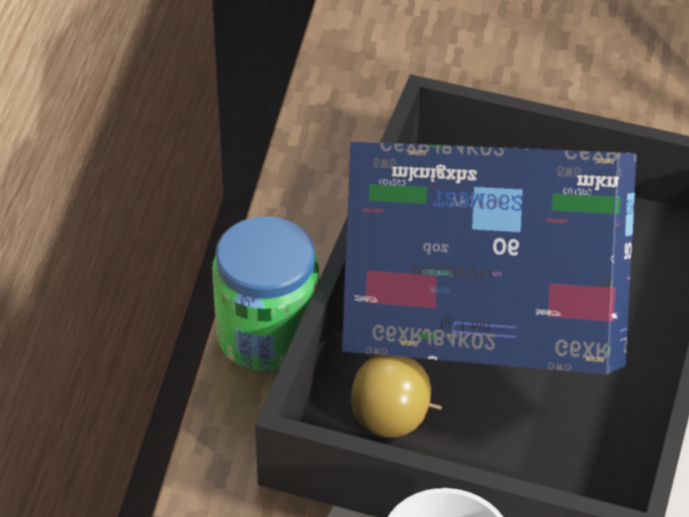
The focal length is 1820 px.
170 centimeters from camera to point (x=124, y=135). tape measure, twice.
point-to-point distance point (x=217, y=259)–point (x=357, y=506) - 18 centimeters
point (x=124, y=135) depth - 170 centimeters
